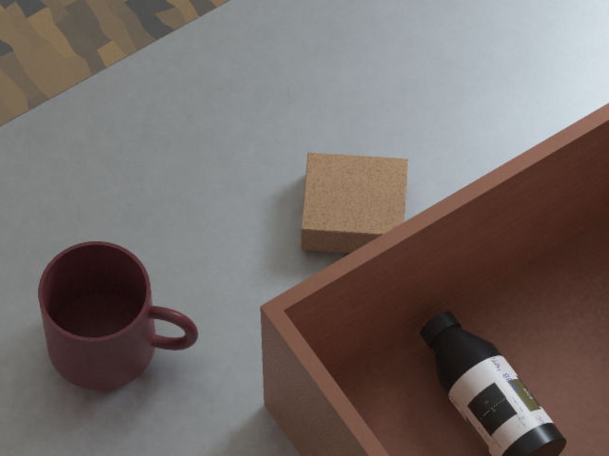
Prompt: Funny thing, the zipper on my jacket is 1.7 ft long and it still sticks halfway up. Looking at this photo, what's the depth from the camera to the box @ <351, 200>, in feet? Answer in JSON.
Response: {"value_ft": 7.9}

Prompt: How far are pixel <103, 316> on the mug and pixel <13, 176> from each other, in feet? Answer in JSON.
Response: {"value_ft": 0.5}

